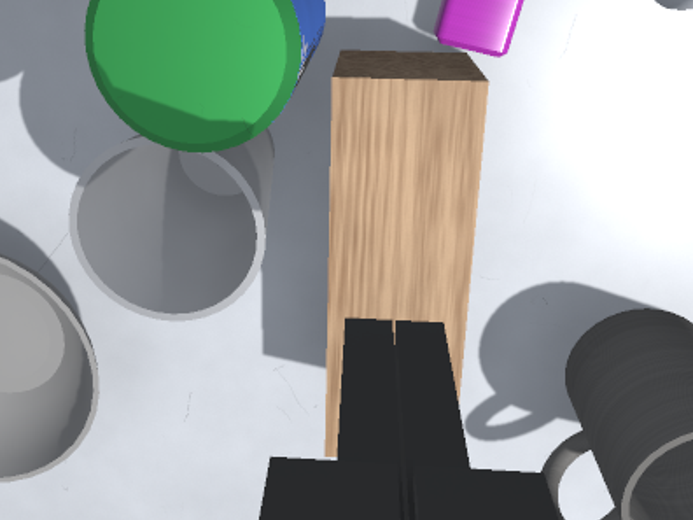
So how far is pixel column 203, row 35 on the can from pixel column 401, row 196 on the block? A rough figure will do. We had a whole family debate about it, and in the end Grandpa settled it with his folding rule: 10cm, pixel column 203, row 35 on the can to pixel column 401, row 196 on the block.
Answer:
10cm
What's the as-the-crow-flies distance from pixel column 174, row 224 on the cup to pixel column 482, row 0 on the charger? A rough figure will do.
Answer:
15cm
